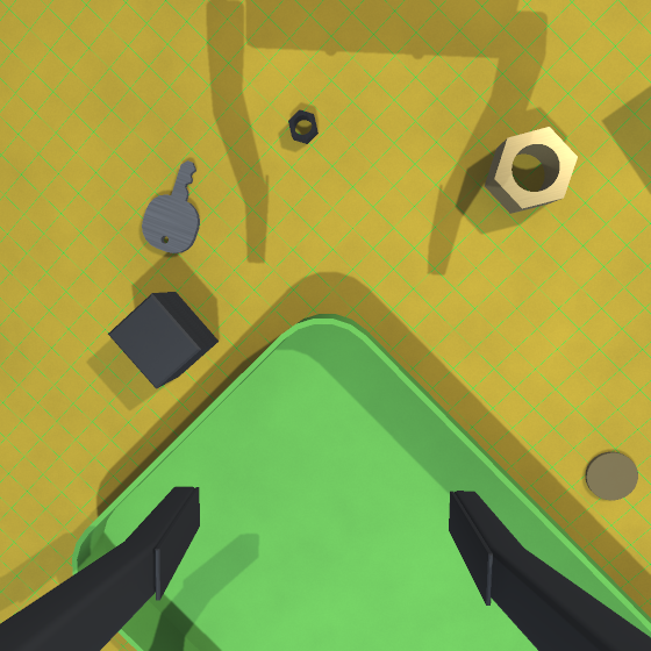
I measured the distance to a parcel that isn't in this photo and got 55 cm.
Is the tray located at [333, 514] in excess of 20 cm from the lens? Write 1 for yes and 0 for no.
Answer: 1
